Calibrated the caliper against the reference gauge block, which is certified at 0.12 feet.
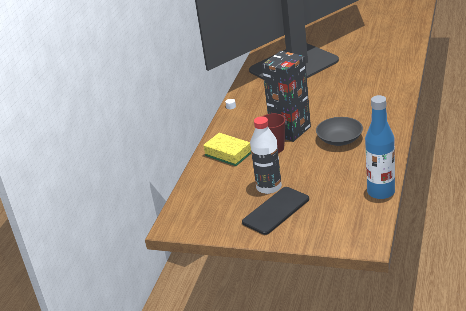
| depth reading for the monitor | 6.9 feet |
